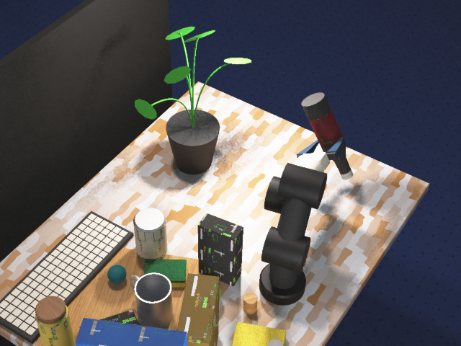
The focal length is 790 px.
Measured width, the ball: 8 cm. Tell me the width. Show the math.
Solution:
Physical size = 8.0 cm (your figure)
Answer: 8.0 cm
